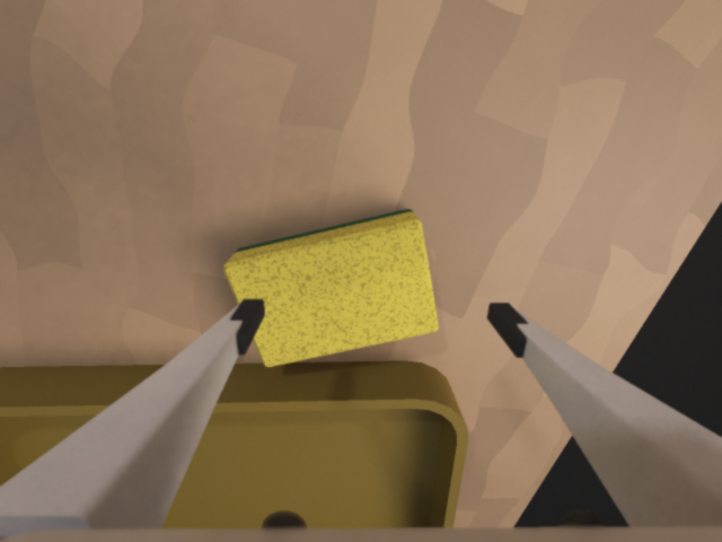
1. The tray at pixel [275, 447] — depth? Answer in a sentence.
The camera is separated from the tray at pixel [275, 447] by 24.4 centimetres.
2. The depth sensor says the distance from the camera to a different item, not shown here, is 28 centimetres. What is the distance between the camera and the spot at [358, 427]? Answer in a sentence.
Measured from the camera, the spot at [358, 427] is 23.9 centimetres away.
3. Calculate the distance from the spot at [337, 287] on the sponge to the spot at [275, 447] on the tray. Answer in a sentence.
The 3D distance between the spot at [337, 287] on the sponge and the spot at [275, 447] on the tray comes to 14.6 centimetres.
